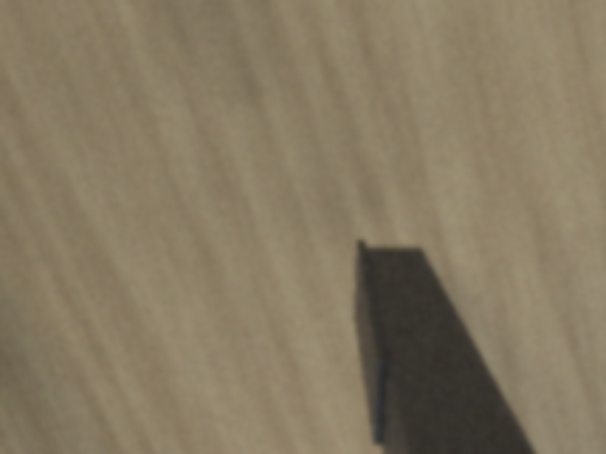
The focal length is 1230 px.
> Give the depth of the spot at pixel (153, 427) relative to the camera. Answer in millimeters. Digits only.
153
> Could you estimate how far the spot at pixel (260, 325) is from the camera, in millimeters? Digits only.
146
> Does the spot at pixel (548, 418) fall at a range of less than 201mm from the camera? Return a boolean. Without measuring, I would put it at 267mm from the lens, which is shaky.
True.
